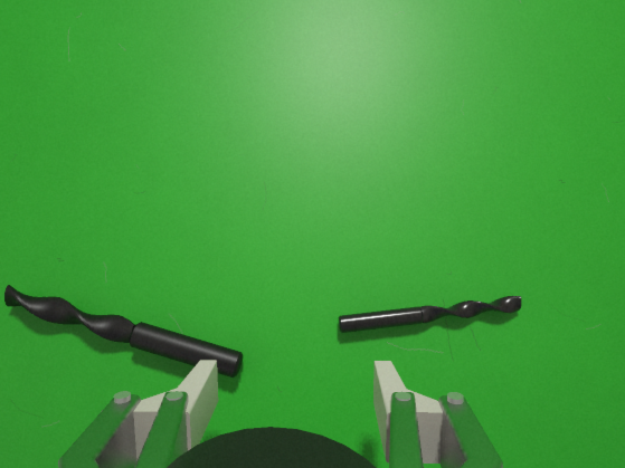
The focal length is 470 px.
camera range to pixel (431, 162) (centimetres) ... 22.4
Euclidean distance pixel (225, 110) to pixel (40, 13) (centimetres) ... 10.9
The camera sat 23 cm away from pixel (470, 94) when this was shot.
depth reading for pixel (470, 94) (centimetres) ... 23
